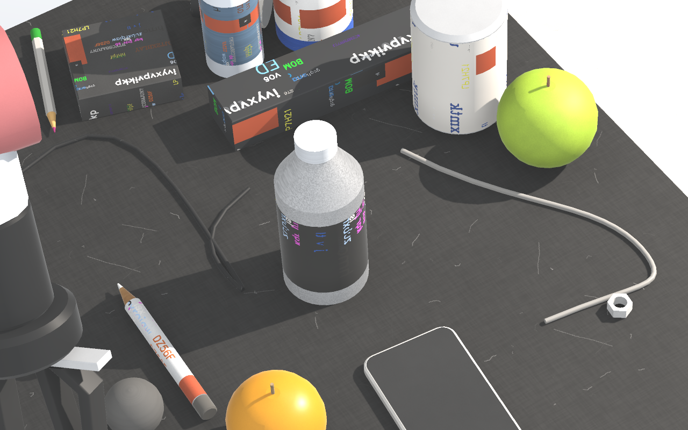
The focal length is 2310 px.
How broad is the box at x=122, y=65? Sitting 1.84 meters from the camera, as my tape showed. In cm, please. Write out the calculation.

Depth = 184.0 cm (given)
Opposite edges: (71, 75), (173, 53)
Apparent size = √((173 - 71)² + (75 - 53)²) = 104 px
True size = depth · apparent size / focal length = 184.0 · 104 / 2310 = 8.3 cm
